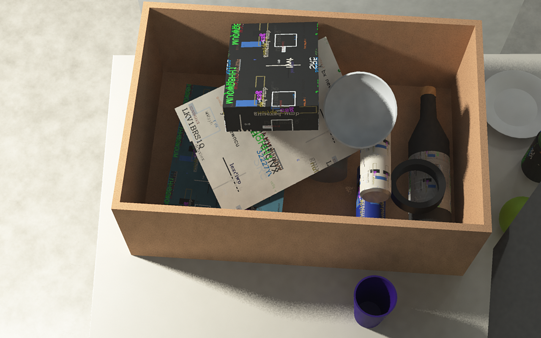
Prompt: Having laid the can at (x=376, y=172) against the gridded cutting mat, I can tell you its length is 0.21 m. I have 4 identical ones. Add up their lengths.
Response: That comes to 0.84 m.

